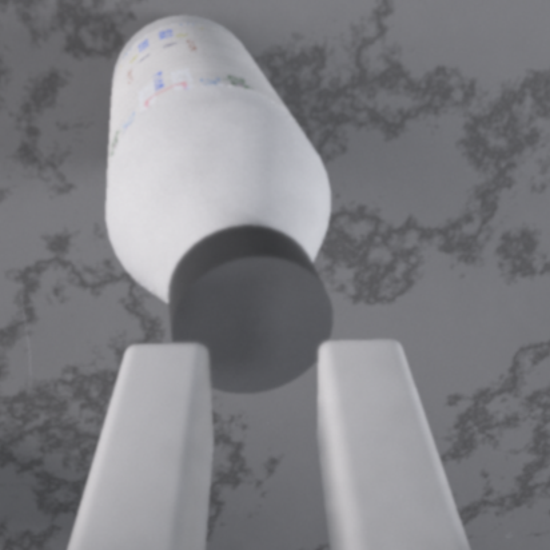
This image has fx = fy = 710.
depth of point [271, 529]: 401 millimeters
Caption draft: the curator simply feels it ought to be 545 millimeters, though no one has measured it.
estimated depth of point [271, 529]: 401 millimeters
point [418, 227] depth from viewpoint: 321 millimeters
